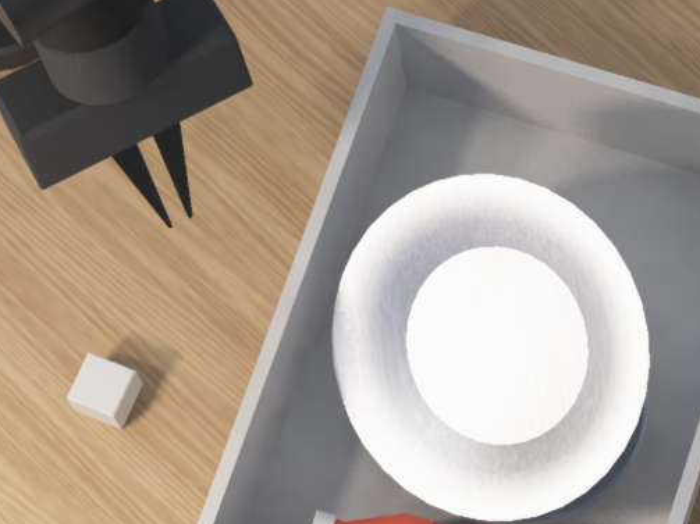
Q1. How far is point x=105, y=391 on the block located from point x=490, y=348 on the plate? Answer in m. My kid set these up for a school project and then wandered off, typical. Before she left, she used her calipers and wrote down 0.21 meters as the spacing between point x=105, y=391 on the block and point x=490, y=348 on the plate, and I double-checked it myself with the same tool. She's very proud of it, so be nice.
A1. 0.21 meters

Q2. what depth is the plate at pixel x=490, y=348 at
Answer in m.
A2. 1.36 meters

